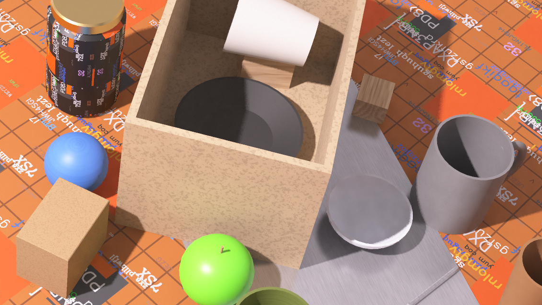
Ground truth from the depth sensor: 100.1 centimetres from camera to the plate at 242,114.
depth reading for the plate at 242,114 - 100.1 centimetres
